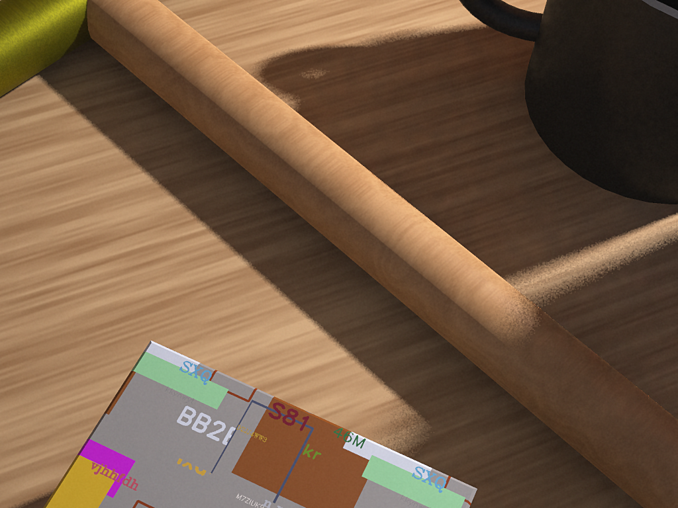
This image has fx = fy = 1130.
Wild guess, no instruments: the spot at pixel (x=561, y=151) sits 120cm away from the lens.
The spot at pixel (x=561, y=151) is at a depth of 38.3cm.
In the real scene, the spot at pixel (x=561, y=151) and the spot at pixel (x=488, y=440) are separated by 10.9cm, point to point.
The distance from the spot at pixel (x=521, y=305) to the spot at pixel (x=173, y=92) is 13.5cm.
